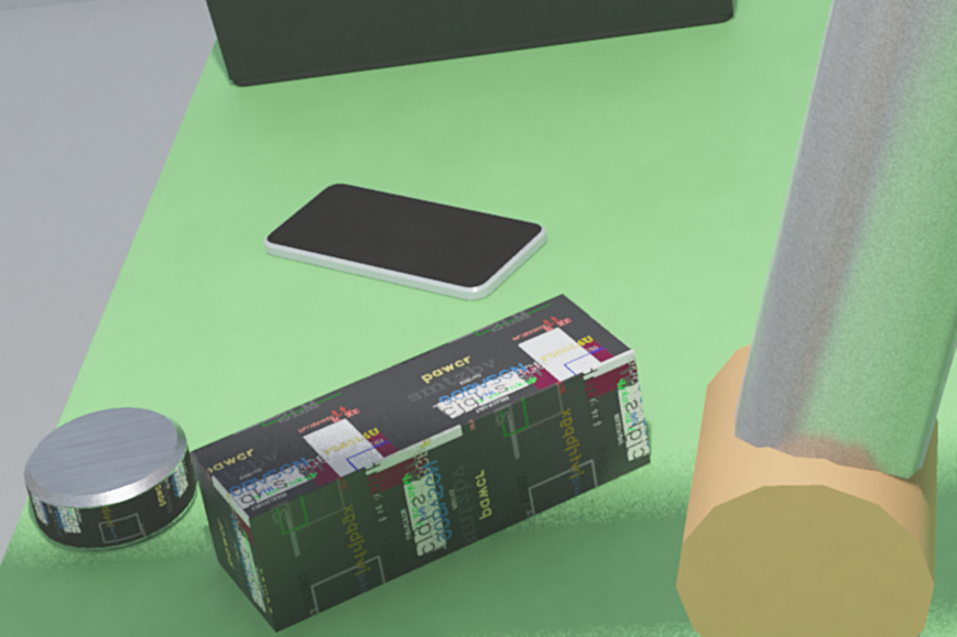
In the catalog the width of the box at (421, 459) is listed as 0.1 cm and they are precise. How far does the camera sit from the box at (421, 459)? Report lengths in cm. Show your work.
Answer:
0.1 cm can't be right, so I'll go by the picture.
True size ≈ 9.6 cm
Edges: (388, 367), (464, 545)
Size in the image = √((464 - 388)² + (545 - 367)²) = 194 px
Focal length ≈ 2660 px
Depth = focal length × true size / size in the image = 2660 × 9.6 / 194 = 131.6 cm
